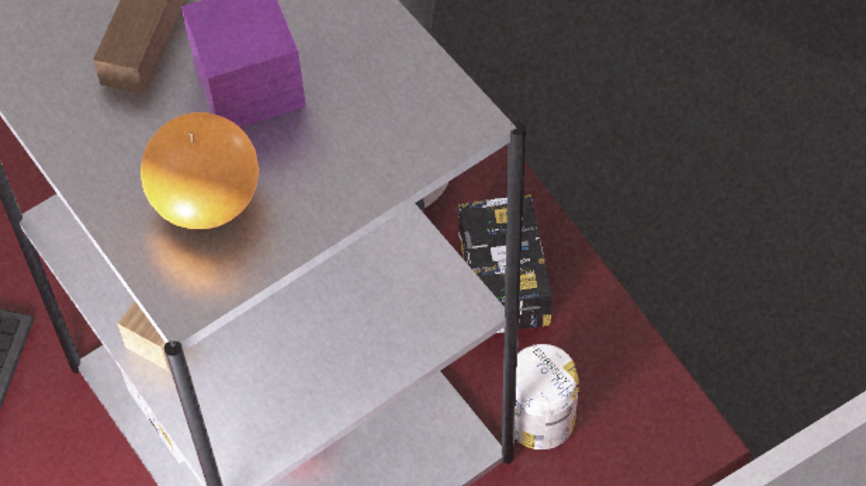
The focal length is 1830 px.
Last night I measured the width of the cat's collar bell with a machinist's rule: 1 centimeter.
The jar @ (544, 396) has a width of 6 centimeters.
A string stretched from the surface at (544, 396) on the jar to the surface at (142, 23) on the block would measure 59 centimeters.
